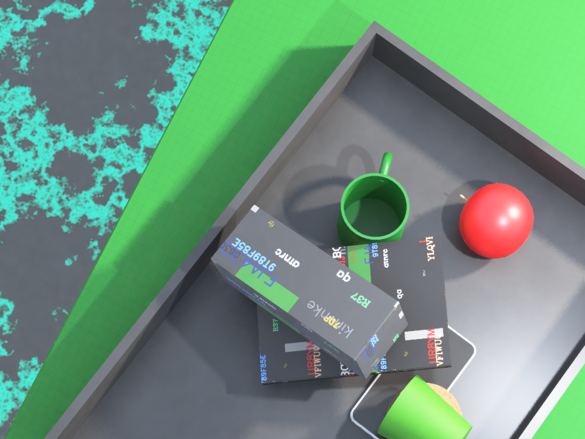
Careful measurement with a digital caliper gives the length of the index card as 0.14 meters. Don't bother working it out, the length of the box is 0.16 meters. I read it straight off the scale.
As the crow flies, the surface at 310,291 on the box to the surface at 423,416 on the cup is 0.14 meters.
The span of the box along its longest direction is 0.16 meters.
